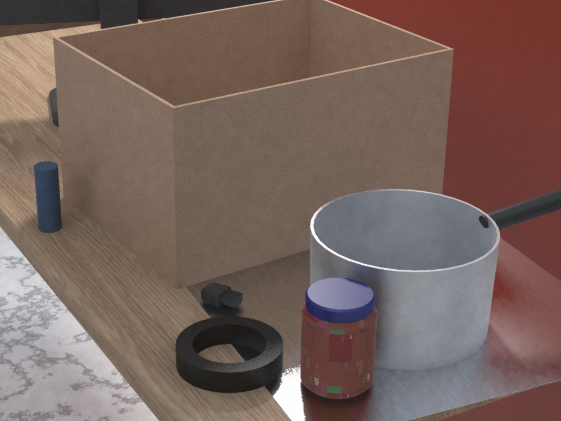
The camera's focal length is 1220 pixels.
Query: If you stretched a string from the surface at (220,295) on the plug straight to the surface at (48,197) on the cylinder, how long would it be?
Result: 11.3 inches.
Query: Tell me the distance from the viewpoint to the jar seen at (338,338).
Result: 45.7 inches.
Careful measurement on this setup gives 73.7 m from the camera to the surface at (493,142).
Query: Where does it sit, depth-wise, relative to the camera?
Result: I think there's been a mix-up: it looks like 73.7 inches, not 73.7 m.
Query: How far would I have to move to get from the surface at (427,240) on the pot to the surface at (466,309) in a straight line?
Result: 6.6 inches.
